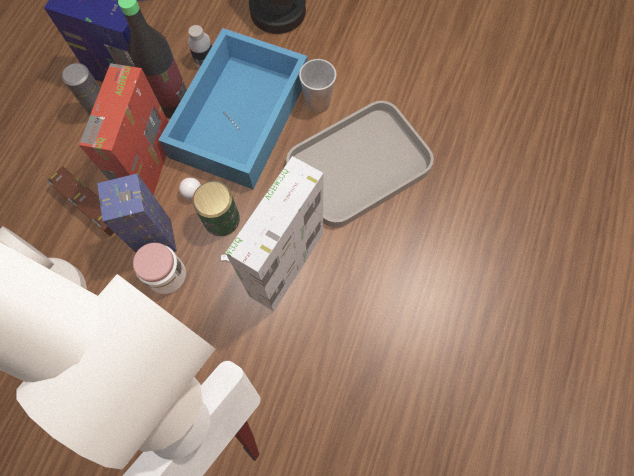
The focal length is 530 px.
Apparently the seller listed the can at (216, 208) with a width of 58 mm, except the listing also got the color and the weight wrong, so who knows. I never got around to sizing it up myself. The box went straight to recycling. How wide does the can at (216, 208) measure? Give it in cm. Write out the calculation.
Distance ≈ 97.3 cm
Edge pixels: (199, 217), (233, 200)
Size in pixels = √((233 - 199)² + (217 - 200)²) = 38 px
Real size = distance × size in pixels / focal length = 97.3 × 38 / 530 = 7.0 cm
